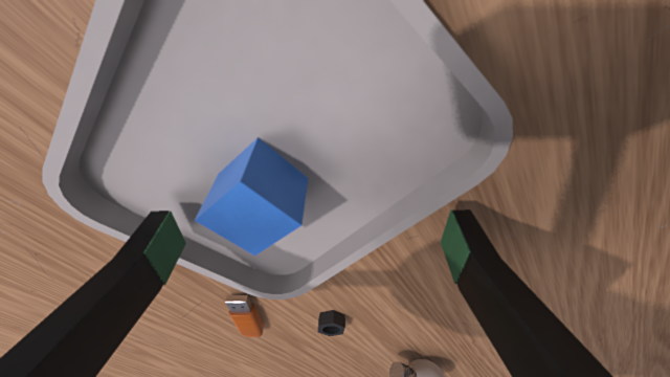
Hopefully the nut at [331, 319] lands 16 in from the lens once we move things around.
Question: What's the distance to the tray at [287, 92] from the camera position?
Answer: about 3.7 in

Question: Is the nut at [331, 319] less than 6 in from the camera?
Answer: no

